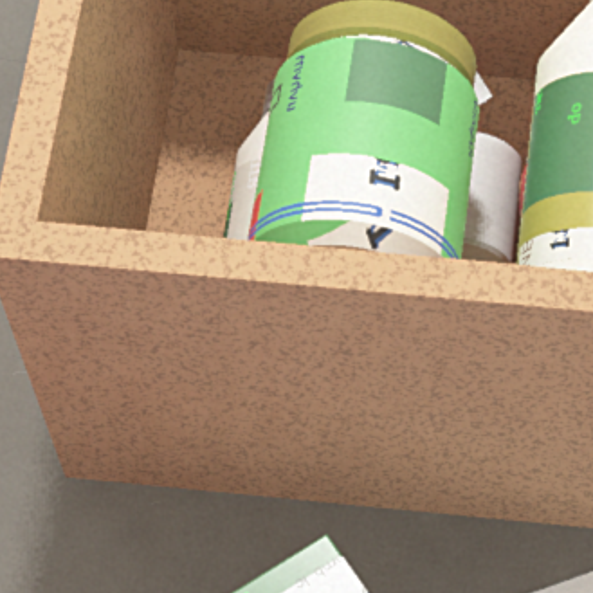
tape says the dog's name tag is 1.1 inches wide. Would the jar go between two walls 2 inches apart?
no
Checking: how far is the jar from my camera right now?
Its depth is about 31 inches.
